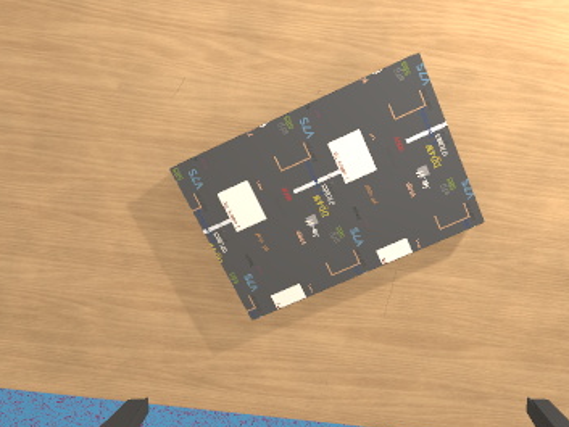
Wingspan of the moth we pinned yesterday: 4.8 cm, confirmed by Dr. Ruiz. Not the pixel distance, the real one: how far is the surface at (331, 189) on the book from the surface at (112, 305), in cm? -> 24.2
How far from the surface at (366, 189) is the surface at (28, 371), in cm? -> 38.2
